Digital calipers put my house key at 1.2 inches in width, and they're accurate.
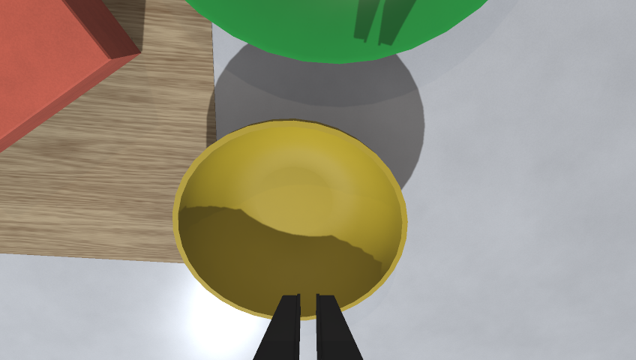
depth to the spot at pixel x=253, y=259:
9.3 inches
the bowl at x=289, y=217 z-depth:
9.2 inches
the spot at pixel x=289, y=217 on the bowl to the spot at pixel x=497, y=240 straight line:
5.7 inches
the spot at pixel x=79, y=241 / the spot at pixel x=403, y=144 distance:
8.9 inches
